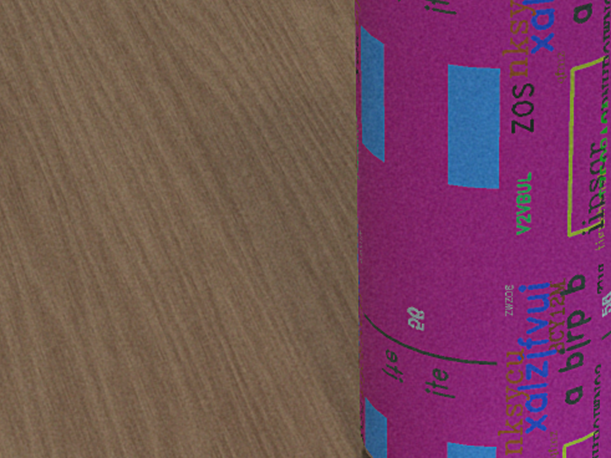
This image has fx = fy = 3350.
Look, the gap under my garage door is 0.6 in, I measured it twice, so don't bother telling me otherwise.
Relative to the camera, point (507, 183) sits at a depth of 24.1 in.
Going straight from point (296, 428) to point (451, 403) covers 2.1 in.
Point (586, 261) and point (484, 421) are 1.5 in apart.
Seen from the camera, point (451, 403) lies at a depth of 25 in.
